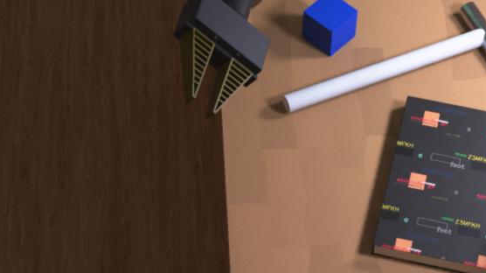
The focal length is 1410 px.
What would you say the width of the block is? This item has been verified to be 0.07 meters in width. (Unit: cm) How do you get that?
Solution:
Physical size: about 7.0 cm (from the question)
No estimate is needed, so the answer is 7.0 cm.
